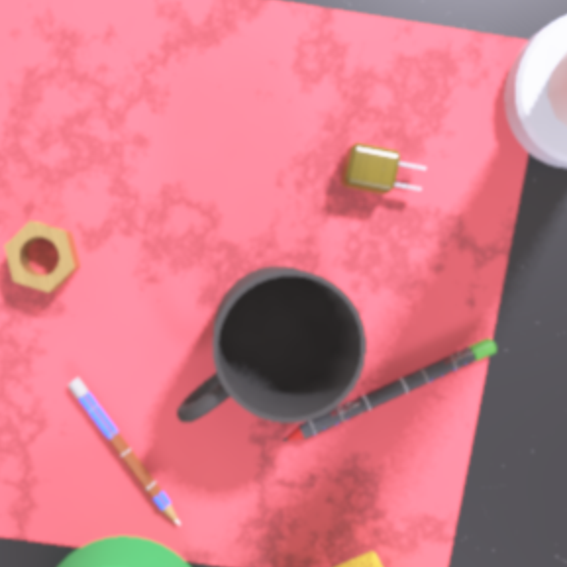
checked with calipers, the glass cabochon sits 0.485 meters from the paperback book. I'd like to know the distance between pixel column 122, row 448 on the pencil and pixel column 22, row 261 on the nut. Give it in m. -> It's about 0.134 meters.
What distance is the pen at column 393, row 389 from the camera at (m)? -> I'd estimate 0.466 meters.
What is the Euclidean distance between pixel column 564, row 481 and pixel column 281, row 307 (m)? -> Around 0.226 meters.
